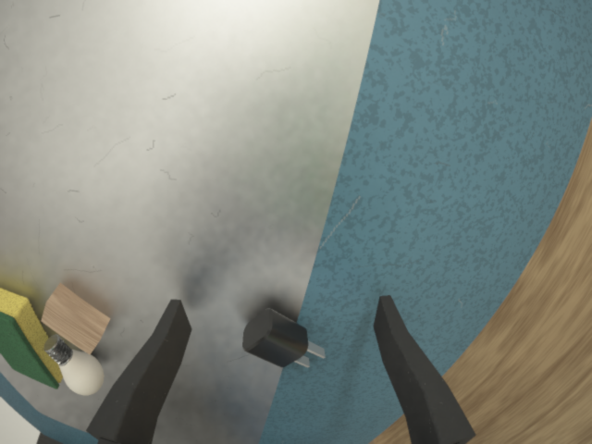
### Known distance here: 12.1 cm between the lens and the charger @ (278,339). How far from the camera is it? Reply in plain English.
That's 12.1 cm.

